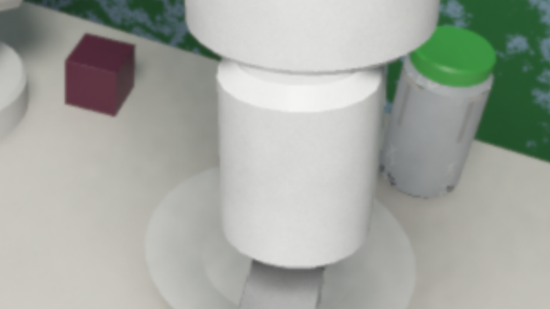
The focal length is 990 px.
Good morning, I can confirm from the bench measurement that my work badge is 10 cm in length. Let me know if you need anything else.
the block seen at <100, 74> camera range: 79.5 cm.
